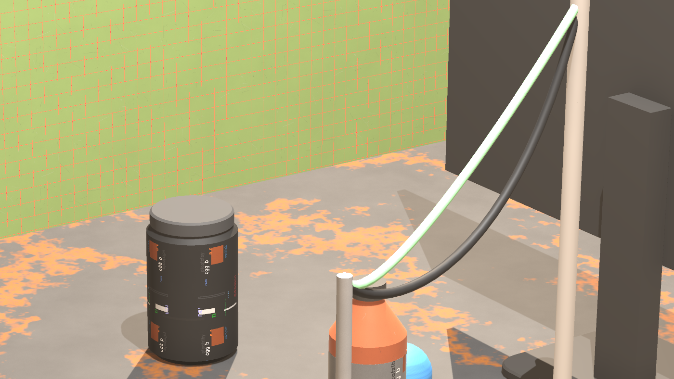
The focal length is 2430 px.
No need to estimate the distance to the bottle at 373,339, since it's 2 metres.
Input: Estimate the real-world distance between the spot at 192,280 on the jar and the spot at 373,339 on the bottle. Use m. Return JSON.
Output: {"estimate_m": 0.25}
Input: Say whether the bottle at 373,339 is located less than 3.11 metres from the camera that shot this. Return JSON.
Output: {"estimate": true}
